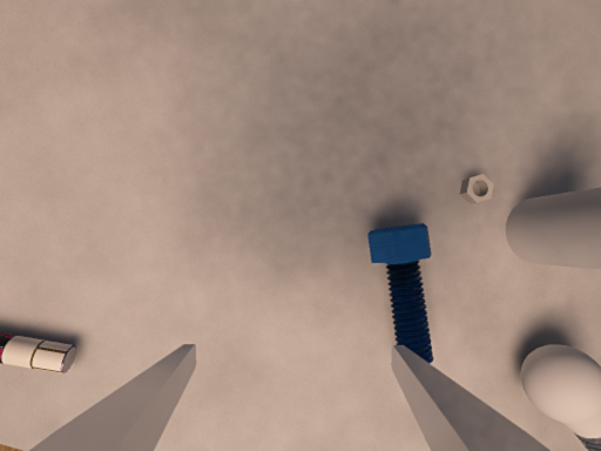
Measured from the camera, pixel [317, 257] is 21.8 centimeters away.
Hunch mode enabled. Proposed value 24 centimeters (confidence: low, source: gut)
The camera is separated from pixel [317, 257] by 21.8 centimeters.
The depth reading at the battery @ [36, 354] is 18.6 centimeters.
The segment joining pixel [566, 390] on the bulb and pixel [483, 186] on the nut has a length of 12 centimeters.
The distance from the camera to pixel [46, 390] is 19.8 centimeters.
